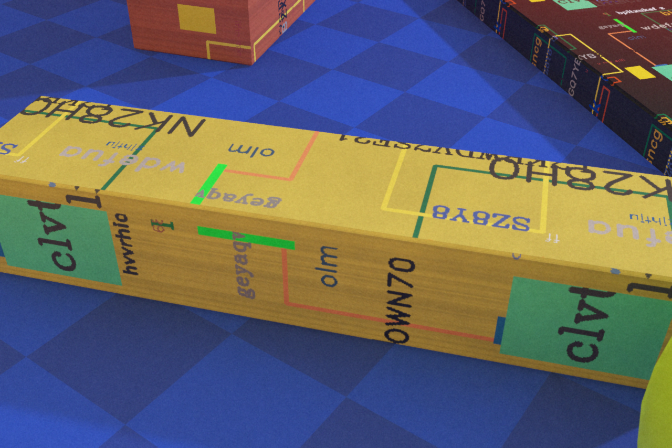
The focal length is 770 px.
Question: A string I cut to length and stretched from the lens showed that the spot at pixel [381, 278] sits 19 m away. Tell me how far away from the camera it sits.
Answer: It looks closer to 19 centimeters, so I'd double-check that 19 m.

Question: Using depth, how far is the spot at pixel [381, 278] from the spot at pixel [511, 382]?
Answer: Approx. 4.2 centimeters

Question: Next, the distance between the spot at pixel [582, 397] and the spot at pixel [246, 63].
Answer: Approx. 21.5 centimeters

